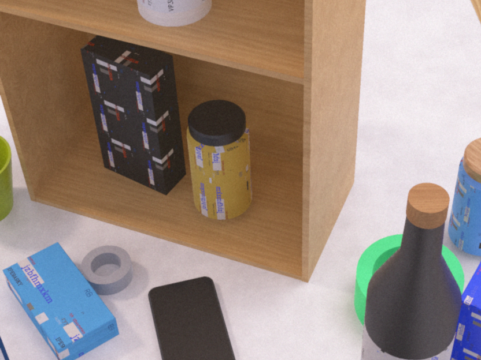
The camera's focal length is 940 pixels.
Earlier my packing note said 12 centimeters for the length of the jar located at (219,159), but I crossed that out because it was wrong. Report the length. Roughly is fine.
14 centimeters.

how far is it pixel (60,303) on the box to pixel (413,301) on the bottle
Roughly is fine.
40 centimeters.

